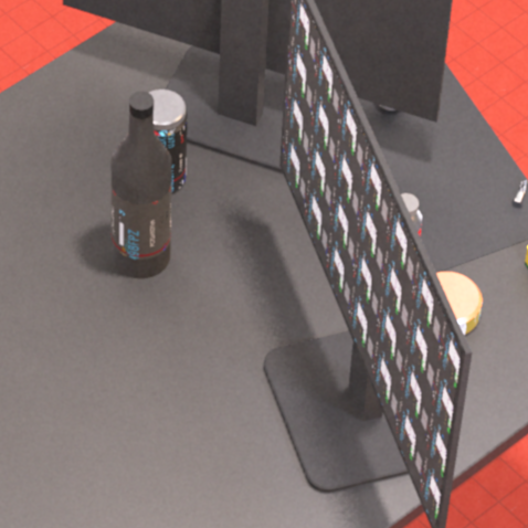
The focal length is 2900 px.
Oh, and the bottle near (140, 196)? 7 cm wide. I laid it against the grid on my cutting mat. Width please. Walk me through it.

True size = 7.0 cm (as stated)
So the width is 7.0 cm.
